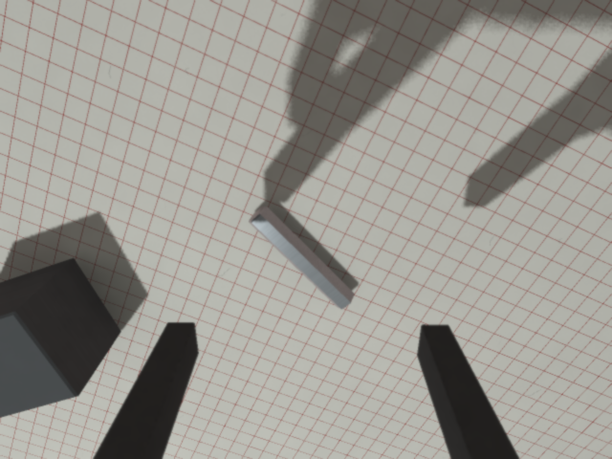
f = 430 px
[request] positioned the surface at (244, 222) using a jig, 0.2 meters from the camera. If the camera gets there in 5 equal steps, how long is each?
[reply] 0.04 meters
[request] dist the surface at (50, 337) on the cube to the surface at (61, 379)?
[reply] 0.018 meters
